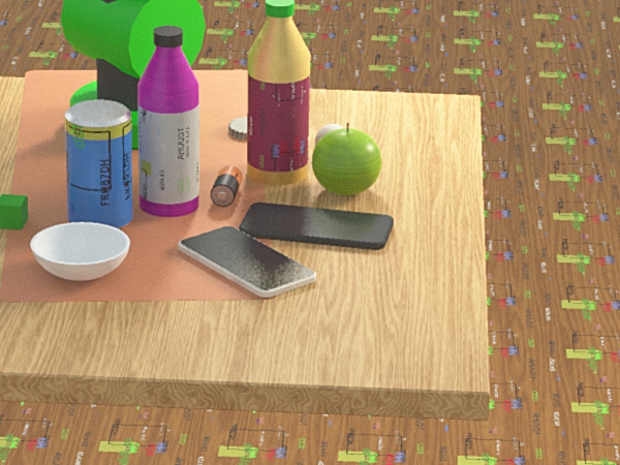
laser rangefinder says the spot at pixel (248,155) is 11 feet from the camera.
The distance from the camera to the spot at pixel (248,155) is 11 feet.
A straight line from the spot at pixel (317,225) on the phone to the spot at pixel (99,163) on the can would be 1 foot long.
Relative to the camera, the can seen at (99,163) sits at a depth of 10 feet.
